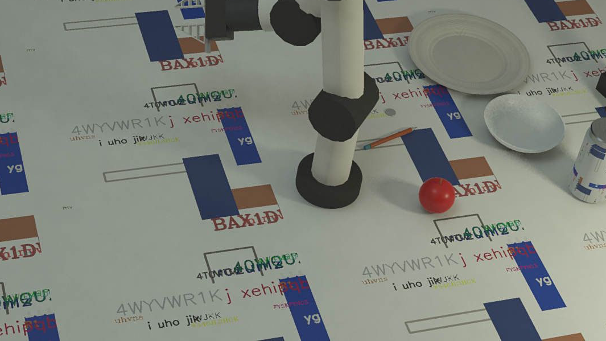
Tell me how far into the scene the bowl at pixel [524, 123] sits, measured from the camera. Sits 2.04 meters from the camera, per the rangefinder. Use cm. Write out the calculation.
Distance = 204.0 cm, as given
There's nothing to calculate: the depth is 204.0 cm.
